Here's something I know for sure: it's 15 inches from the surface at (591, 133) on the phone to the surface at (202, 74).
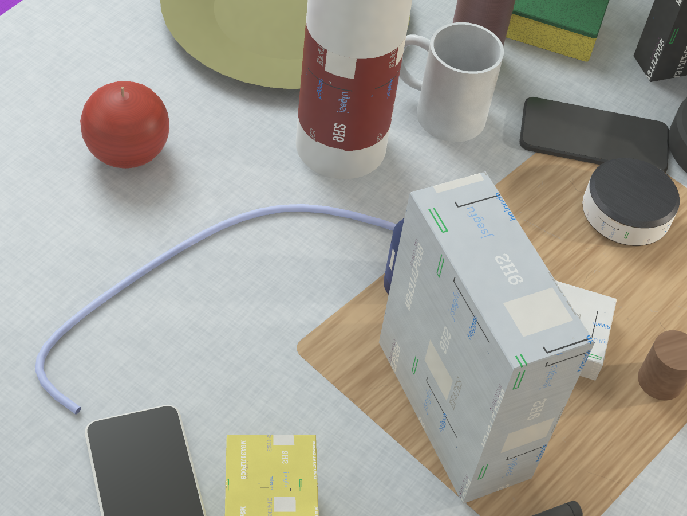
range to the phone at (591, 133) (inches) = 45.7
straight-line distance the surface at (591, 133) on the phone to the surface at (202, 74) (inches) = 15
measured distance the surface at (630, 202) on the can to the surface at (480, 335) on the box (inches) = 13.3
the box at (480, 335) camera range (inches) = 31.6
